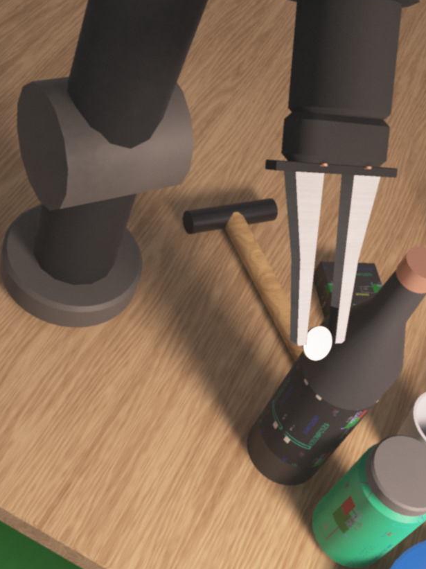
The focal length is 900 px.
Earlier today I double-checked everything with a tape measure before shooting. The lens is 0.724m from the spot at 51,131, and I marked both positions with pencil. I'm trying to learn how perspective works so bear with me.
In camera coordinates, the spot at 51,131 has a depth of 0.724m.
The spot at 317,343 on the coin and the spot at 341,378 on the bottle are 0.144m apart.
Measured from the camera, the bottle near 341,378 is 0.71m away.
